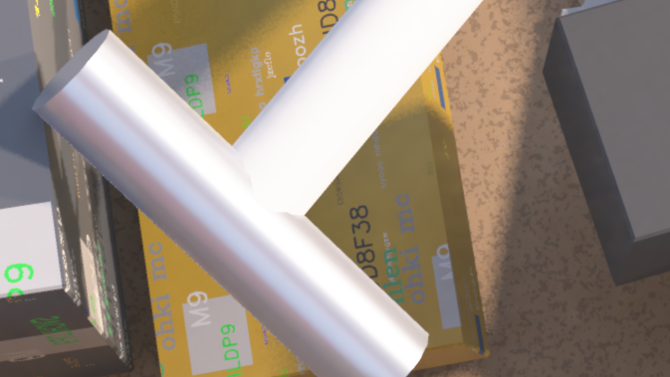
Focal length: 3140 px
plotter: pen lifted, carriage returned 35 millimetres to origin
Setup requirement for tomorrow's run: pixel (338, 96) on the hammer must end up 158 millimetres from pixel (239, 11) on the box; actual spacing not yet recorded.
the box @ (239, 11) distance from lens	894 millimetres
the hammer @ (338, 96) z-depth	768 millimetres
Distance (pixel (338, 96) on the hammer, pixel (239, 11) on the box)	131 millimetres
